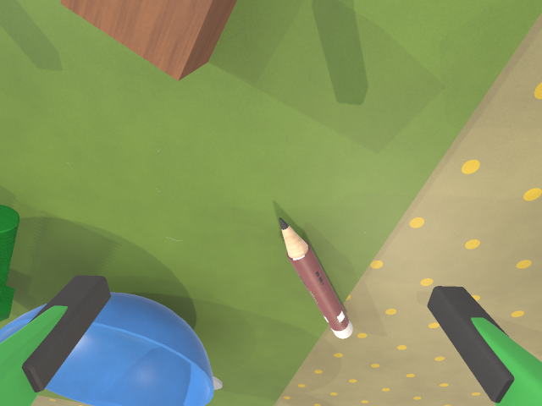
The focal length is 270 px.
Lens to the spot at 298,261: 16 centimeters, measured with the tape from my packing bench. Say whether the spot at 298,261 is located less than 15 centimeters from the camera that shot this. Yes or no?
no
